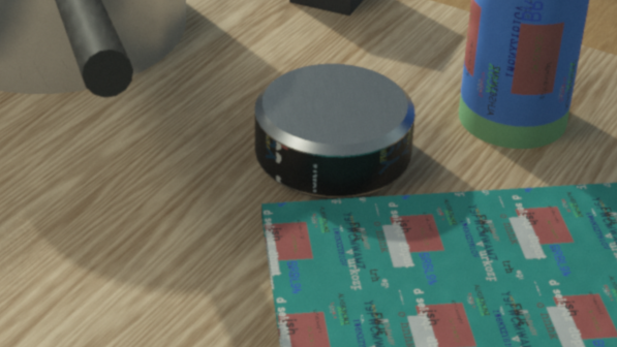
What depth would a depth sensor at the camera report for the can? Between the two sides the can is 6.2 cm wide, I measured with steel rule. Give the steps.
Physical span = 6.2 cm, as given
Endpoints: (254, 131), (412, 131)
Span in the image = 412 - 254 = 158 px
Focal length ≈ 1160 px
Depth = focal length * physical span / span in the image = 1160 * 6.2 / 158 = 45.5 cm
